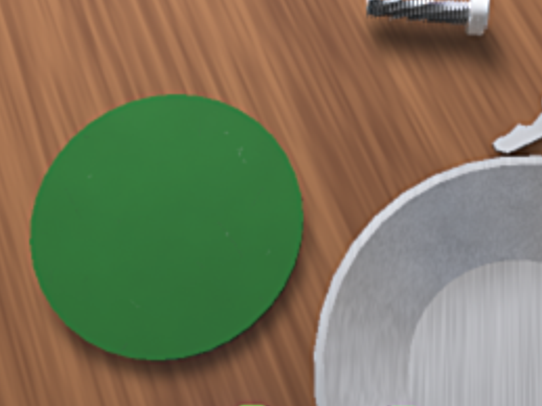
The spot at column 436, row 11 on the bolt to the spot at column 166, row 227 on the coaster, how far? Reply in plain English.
Close to 13.5 cm.
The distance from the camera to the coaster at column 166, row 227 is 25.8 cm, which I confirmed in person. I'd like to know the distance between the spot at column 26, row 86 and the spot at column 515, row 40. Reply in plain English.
I get 20.2 cm.
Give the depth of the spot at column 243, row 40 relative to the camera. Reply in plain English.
28.4 cm.
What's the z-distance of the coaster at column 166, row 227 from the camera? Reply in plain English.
25.8 cm.
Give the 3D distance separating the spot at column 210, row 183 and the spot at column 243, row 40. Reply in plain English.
It comes to 6.5 cm.
